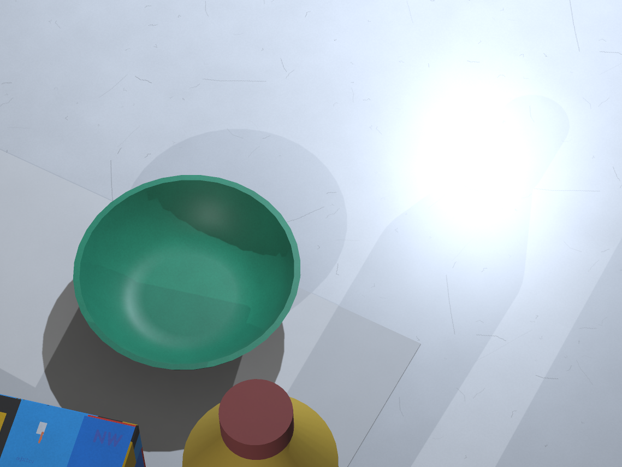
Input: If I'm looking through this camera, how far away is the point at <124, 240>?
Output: 1172 millimetres
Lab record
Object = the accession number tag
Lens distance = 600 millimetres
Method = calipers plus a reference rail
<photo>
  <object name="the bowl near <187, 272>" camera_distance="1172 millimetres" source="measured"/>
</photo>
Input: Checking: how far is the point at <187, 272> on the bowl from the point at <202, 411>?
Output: 74 millimetres
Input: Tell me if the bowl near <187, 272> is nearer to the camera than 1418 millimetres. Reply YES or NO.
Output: YES
